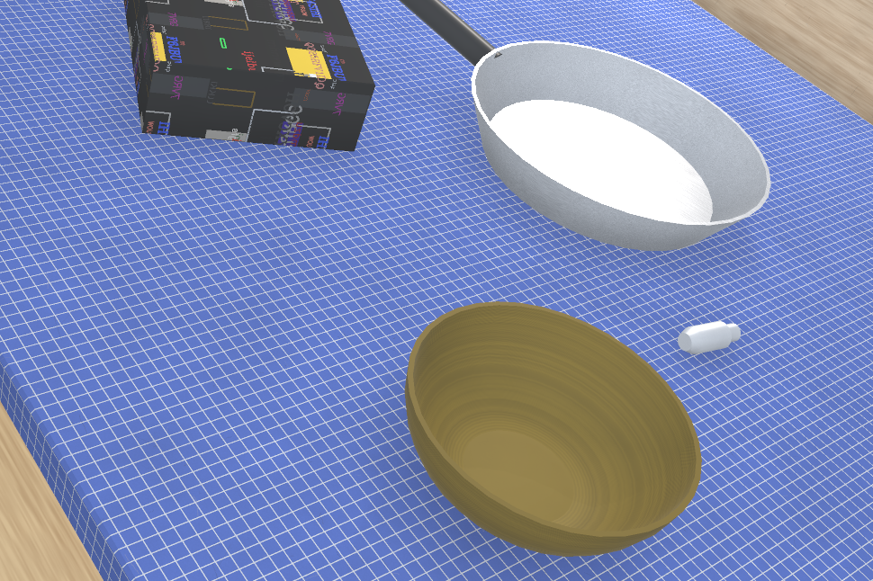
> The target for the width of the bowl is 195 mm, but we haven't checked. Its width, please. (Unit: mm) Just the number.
156
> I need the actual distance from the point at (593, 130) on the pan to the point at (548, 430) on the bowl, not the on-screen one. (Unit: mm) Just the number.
364
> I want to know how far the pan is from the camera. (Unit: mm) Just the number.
951
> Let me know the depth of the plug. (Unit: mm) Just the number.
748
